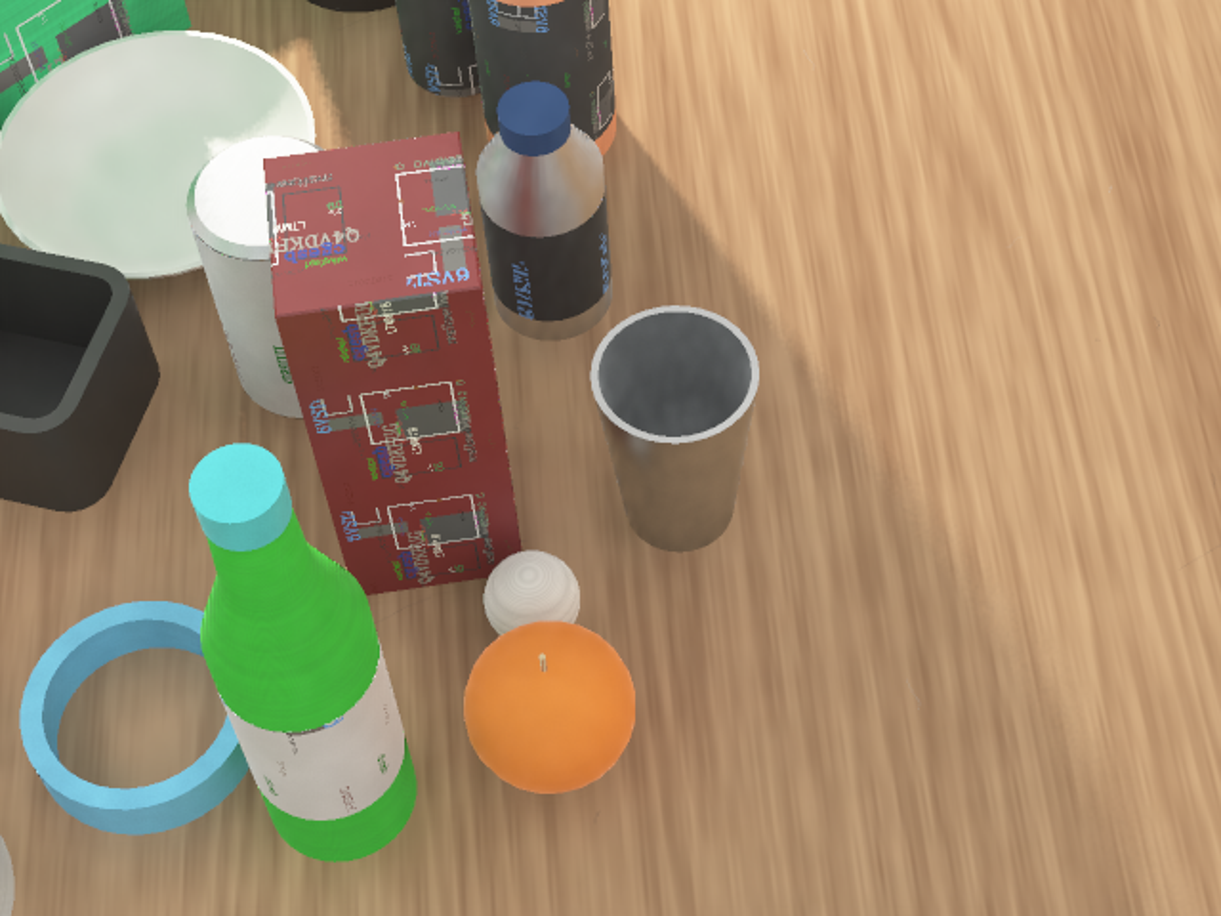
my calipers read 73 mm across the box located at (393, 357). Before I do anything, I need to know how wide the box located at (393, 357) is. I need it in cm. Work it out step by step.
True size = 7.3 cm (as stated)
So the width is 7.3 cm.
